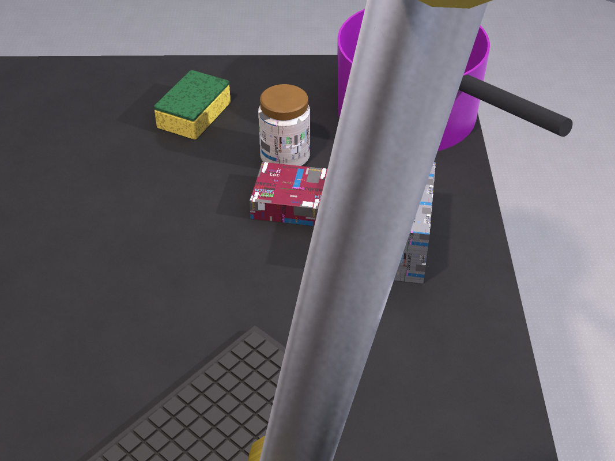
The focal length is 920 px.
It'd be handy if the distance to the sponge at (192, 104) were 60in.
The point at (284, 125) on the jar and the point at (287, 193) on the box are 3.5in apart.
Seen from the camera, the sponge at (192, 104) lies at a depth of 49in.
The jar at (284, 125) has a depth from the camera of 45.1in.
